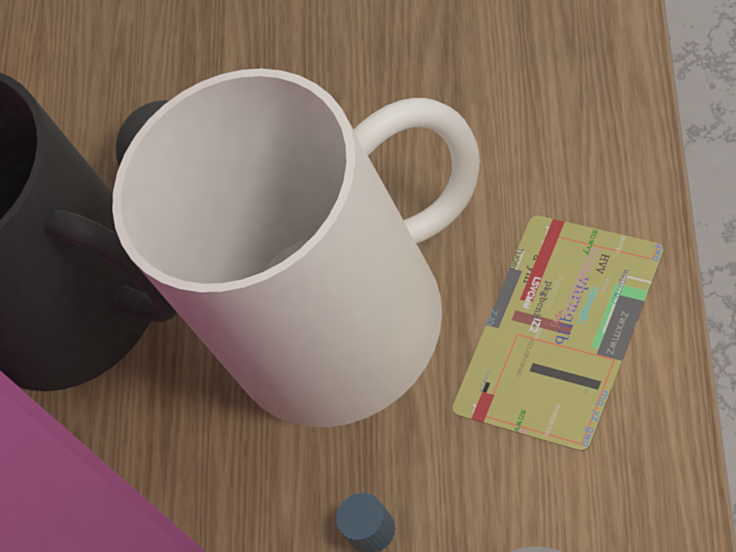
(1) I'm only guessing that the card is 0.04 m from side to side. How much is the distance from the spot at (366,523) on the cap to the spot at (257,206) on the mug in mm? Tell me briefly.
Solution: About 130 millimetres.
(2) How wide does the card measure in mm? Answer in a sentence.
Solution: My estimate is 54 millimetres.
